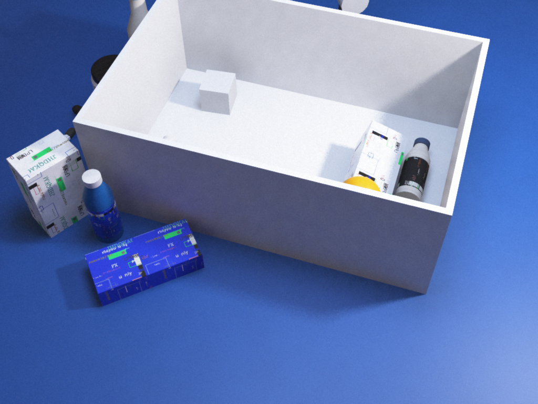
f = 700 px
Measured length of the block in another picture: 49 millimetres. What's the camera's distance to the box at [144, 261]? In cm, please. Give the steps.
Actual size ≈ 17.8 cm
Endpoints: (93, 280), (196, 242)
Size in the image = √((196 − 93)² + (280 − 242)²) = 110 px
Depth = focal length × actual size / size in the image = 700 × 17.8 / 110 = 113.3 cm
